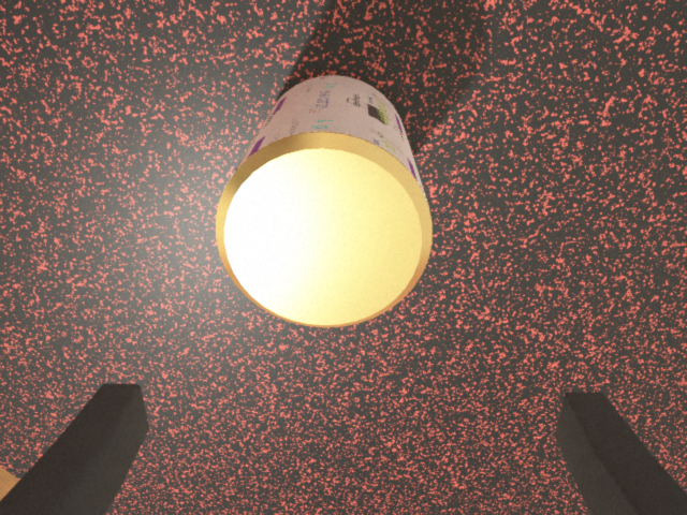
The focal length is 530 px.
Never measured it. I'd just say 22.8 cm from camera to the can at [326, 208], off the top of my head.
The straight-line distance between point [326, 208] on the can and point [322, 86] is 8.3 cm.
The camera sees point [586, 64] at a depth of 25.2 cm.
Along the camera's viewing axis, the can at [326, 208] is 17.1 cm out.
